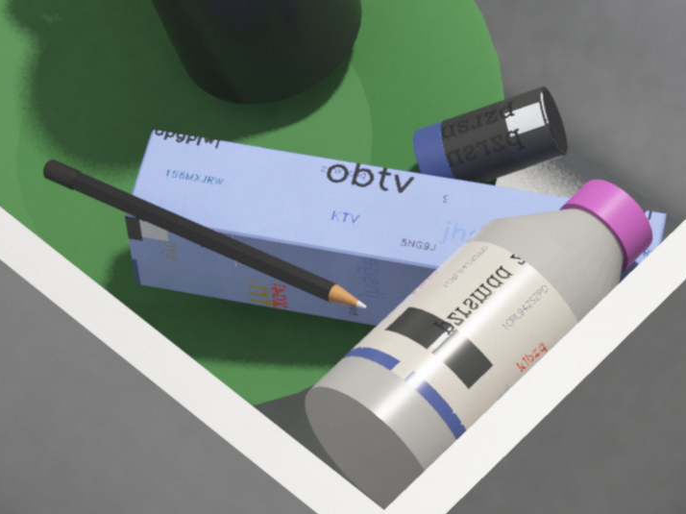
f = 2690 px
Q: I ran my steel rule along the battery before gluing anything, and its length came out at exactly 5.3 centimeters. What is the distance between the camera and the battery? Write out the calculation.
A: True size ~ 5.3 cm (from the question)
Edge pixels: (419, 166), (560, 118)
Size in the image = sqrt((560 - 419)**2 + (166 - 118)**2) = 149 px
Depth = focal length * true size / size in the image = 2690 * 5.3 / 149 = 95.7 cm
